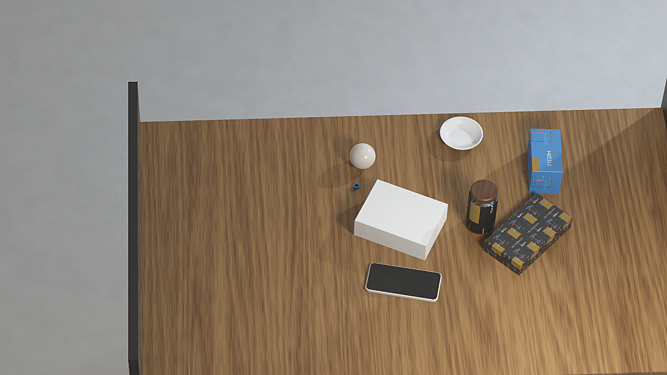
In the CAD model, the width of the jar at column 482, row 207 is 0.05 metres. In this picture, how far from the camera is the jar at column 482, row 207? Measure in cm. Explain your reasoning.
Real span = 5.0 cm (as stated)
Opposite edges: (467, 205), (496, 208)
Apparent span = sqrt((496 - 467)^2 + (208 - 205)^2) = 29 px
Focal length: about 2300 px
Distance = focal length * real span / apparent span = 2300 * 5.0 / 29 = 396.6 cm
